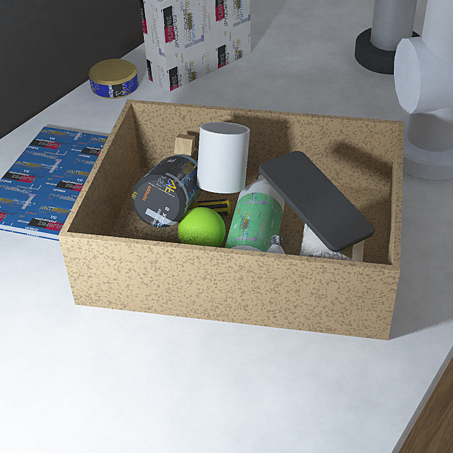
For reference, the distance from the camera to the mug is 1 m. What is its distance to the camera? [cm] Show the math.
Depth ≈ 100.0 cm (from the question)
So the depth is 100.0 cm.
